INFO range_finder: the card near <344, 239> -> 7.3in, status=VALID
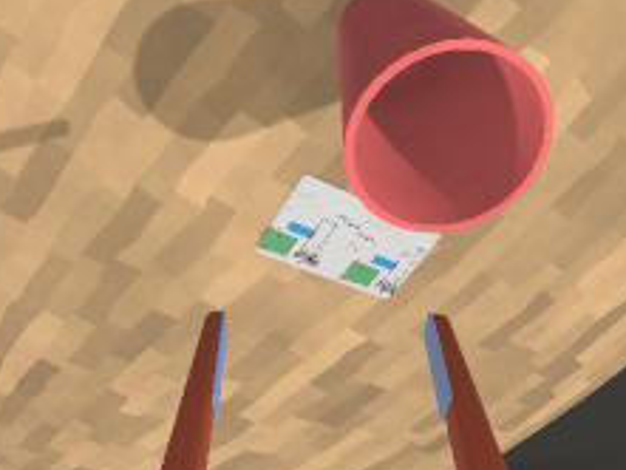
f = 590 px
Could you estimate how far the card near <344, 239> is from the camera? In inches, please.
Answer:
7.3in.
